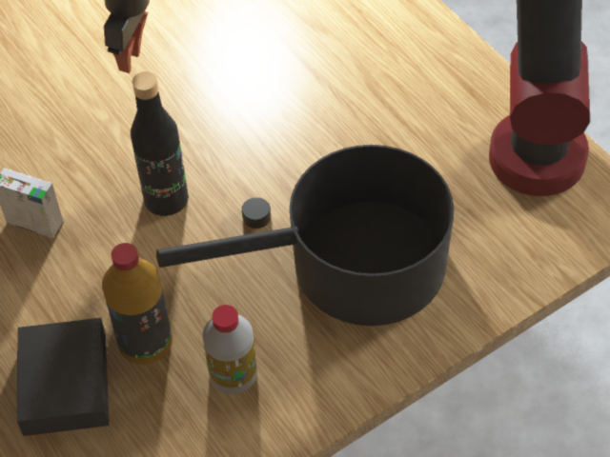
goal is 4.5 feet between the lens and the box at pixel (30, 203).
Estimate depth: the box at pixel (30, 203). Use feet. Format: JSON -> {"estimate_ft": 5.6}
